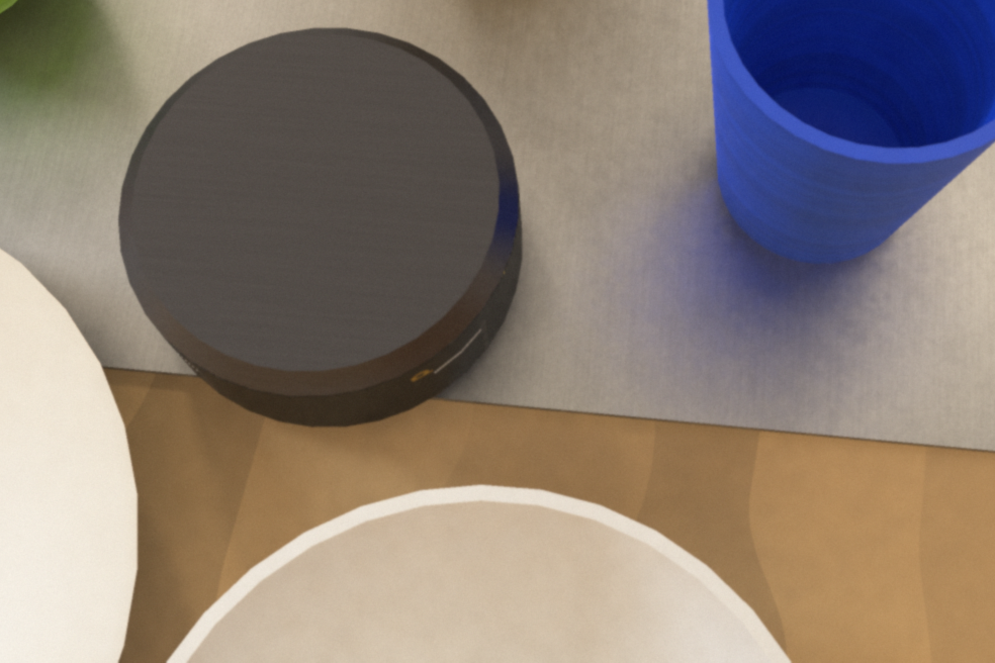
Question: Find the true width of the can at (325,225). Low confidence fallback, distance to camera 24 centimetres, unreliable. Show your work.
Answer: Distance from the camera ~ 29.7 cm
Edges: (118, 227), (521, 227)
Span in pixels = 521 - 118 = 403 px
Focal length ~ 1410 px
Physical span = distance from the camera * span in pixels / focal length = 29.7 * 403 / 1410 = 8.5 cm
